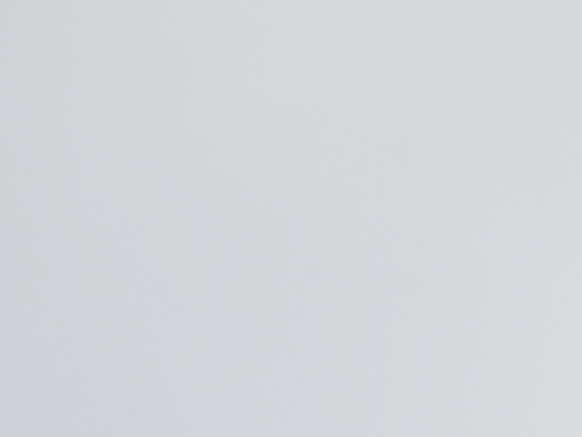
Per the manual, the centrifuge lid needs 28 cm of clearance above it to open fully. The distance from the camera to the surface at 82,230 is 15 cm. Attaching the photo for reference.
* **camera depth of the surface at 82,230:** 15 cm
